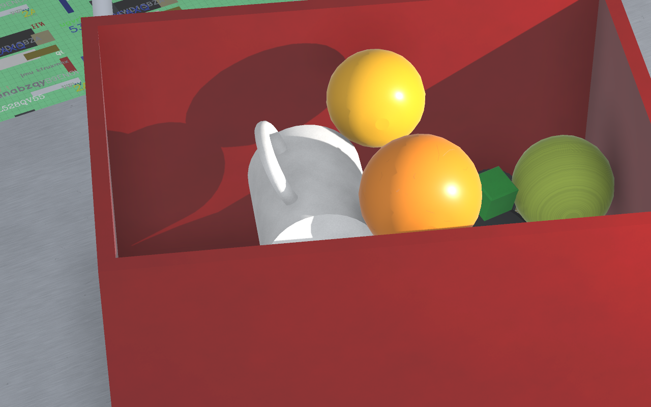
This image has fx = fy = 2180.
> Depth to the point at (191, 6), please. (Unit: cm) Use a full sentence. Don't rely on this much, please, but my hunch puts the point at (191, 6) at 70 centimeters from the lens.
The point at (191, 6) sits 338 centimeters from the camera.
